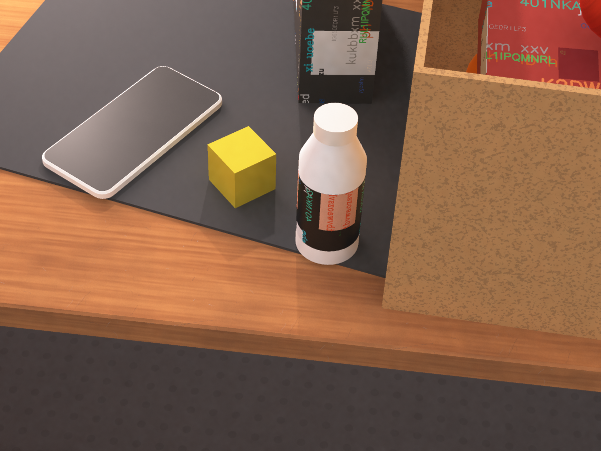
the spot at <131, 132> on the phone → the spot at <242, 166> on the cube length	4.7 inches
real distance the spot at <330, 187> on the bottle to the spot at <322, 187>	0.2 inches
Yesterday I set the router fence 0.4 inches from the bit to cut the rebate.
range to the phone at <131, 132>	36.2 inches
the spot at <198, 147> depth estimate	36.3 inches
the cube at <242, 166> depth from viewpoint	33.6 inches
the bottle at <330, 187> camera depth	30.7 inches
